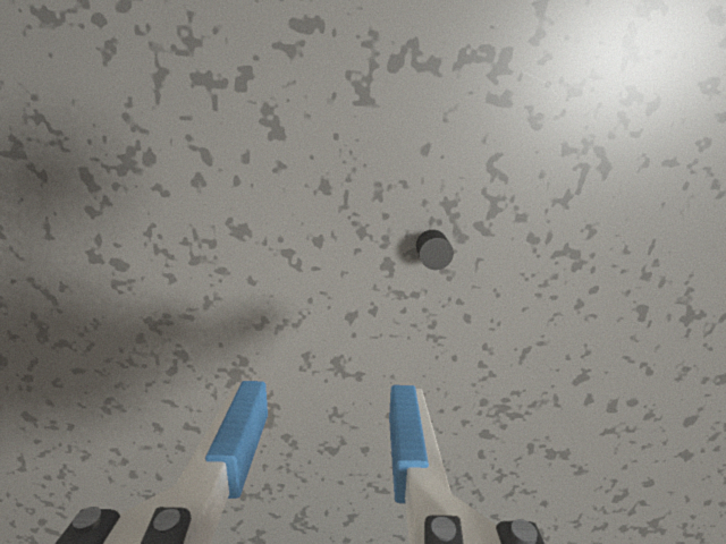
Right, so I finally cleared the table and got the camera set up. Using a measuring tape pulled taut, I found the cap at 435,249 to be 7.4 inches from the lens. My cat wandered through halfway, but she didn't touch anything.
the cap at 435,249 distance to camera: 7.4 inches
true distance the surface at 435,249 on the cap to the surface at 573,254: 2.9 inches
